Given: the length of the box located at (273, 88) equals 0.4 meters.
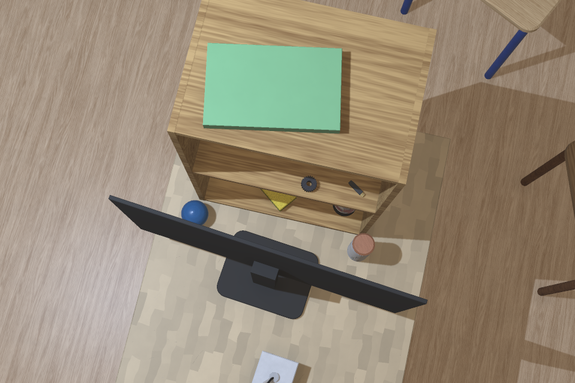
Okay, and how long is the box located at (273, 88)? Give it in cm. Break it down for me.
Real size = 40.0 cm (given)
No estimate is needed, so the answer is 40.0 cm.
